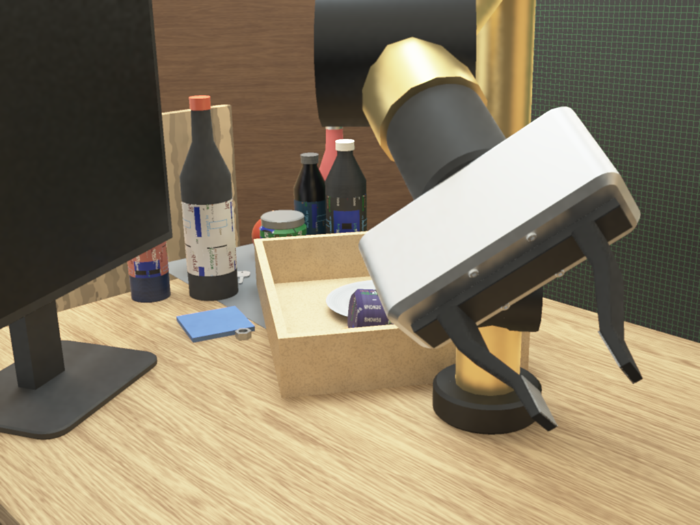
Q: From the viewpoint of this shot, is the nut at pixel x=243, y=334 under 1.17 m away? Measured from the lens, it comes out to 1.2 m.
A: No.
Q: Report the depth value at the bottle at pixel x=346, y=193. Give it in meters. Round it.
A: The range from the camera to the bottle at pixel x=346, y=193 is 1.42 m.
